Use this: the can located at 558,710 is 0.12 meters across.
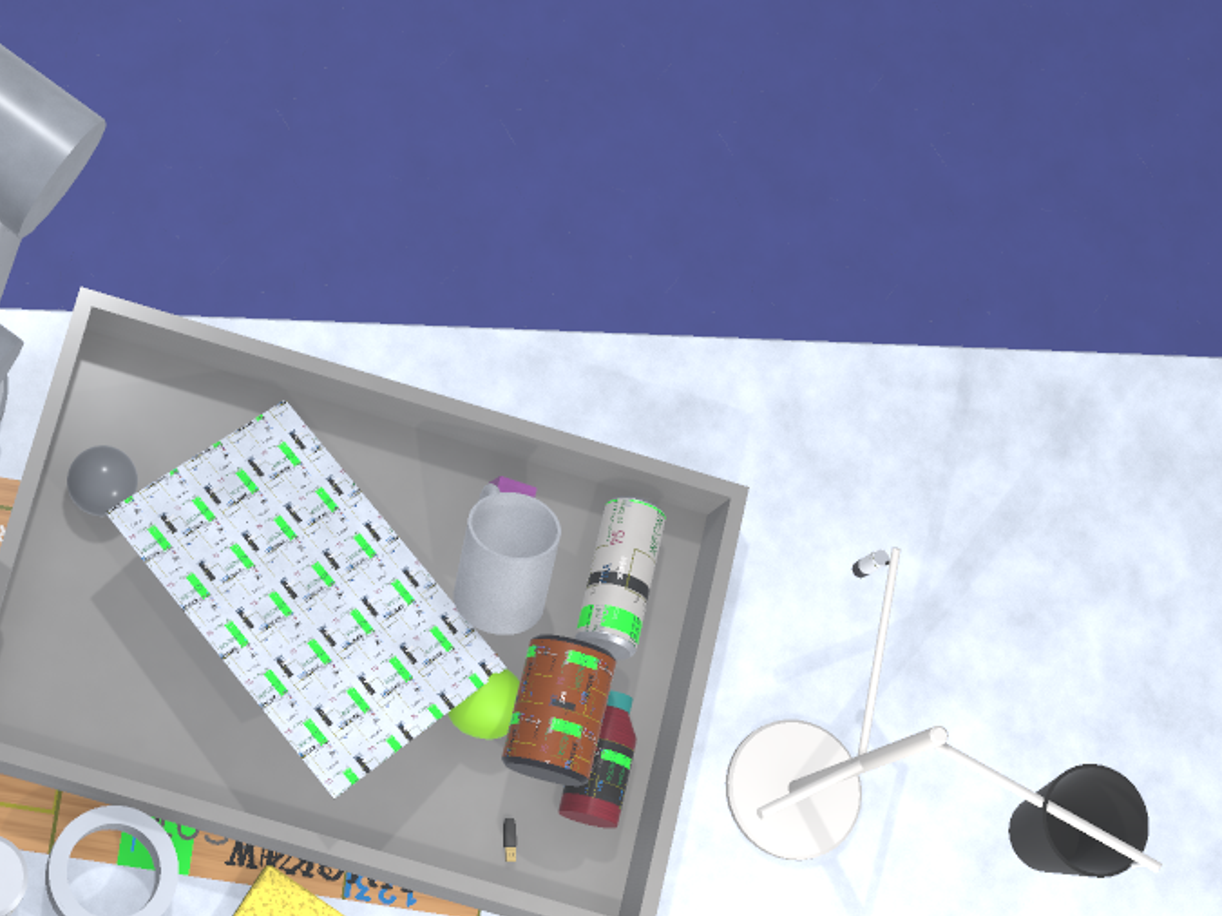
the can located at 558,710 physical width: 0.12 meters
